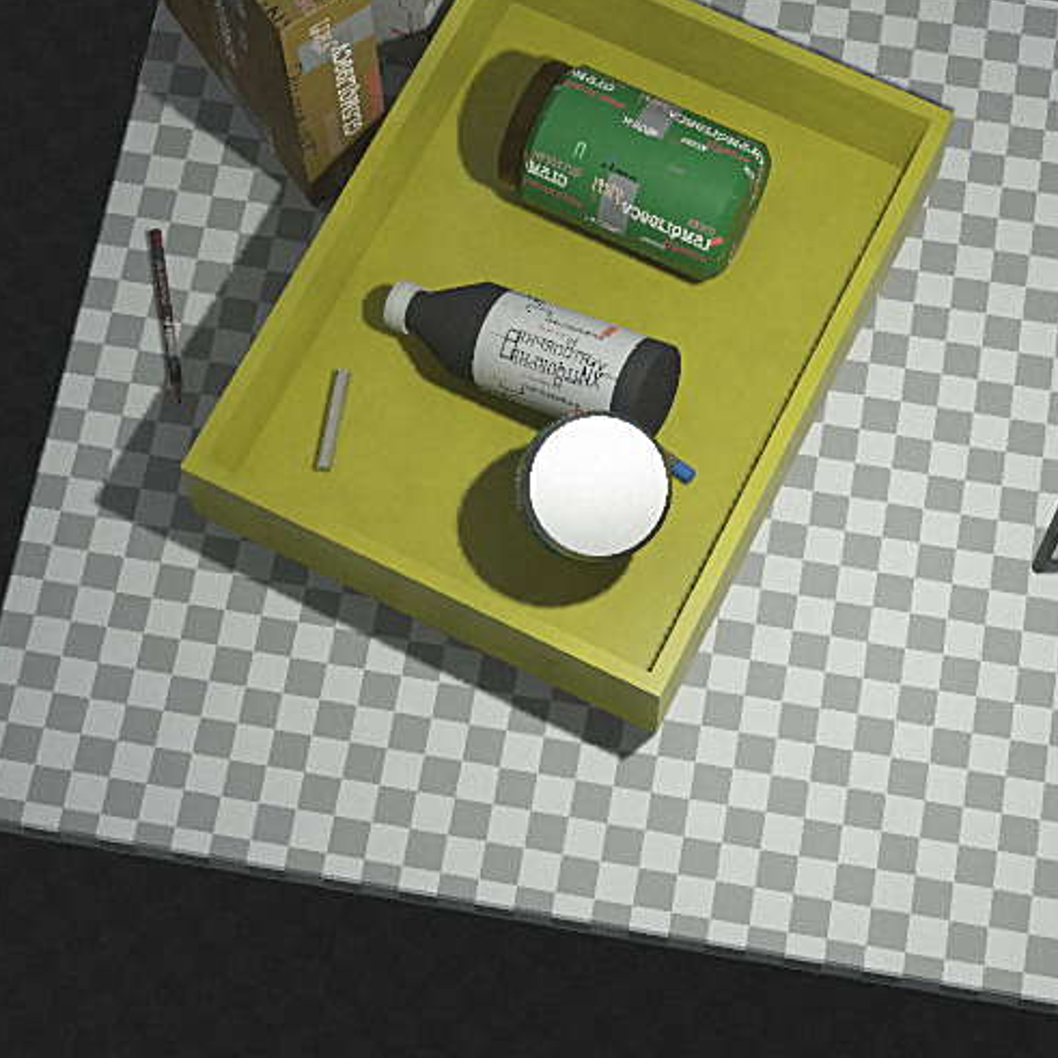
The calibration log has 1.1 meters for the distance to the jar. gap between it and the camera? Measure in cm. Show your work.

Depth: about 110.0 cm (given)
No estimate is needed, so the answer is 110.0 cm.
